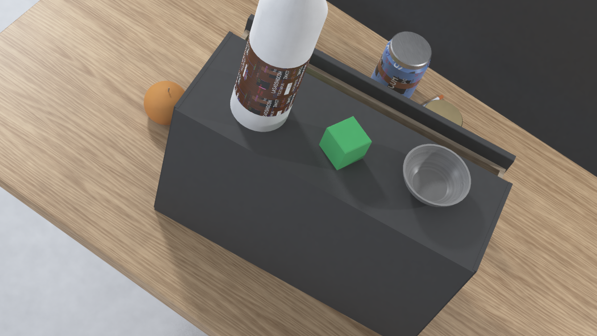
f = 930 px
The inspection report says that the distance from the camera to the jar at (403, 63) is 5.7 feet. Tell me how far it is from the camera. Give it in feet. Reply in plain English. It's 5.7 feet away.
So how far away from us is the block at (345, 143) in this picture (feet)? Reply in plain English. That's 4.4 feet.
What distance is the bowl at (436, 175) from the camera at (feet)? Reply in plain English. The depth is 4.6 feet.
